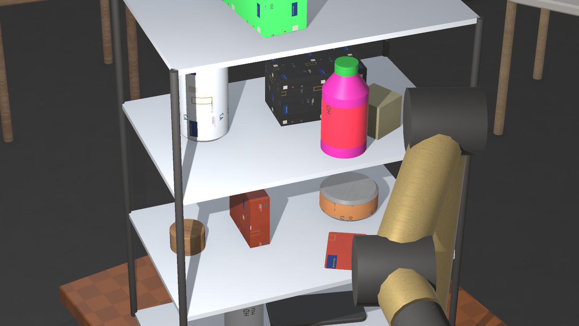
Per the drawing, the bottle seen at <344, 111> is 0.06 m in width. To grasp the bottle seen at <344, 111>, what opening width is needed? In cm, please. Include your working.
Actual span ≈ 6.0 cm (as stated)
So the width is 6.0 cm.
